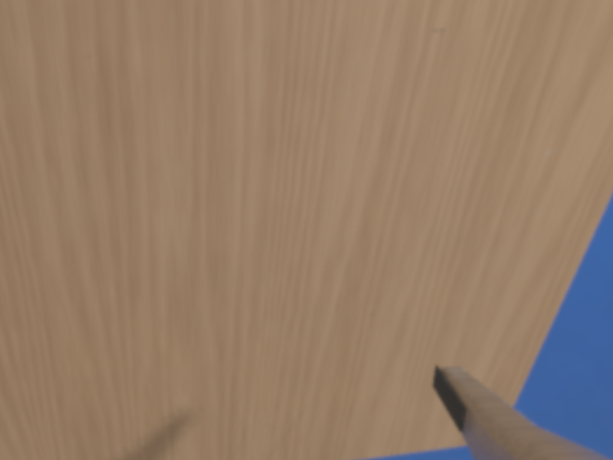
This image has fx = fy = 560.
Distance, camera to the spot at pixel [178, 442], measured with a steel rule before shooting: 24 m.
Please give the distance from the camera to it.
About 24.4 cm, going by the photo. Is 24 m a typo?
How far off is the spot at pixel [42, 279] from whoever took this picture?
about 17.5 cm
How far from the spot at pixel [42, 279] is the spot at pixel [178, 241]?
about 4.7 cm
